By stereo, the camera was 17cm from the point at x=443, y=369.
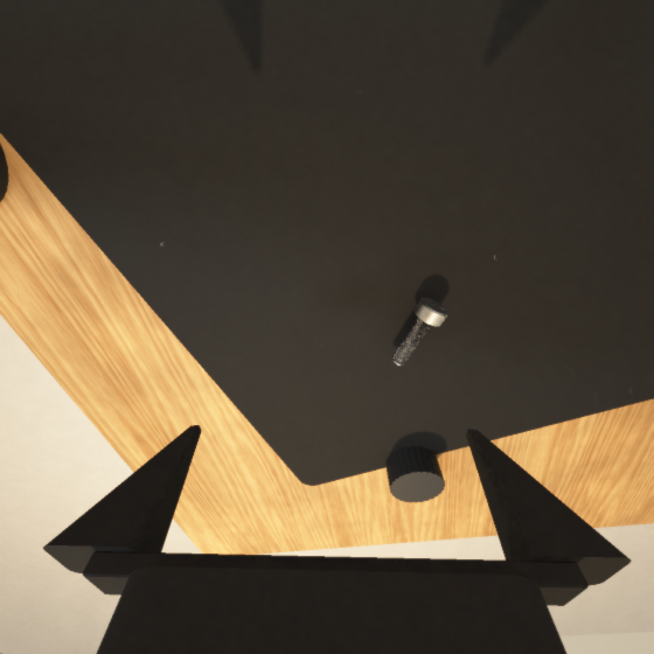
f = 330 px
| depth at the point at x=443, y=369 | 17cm |
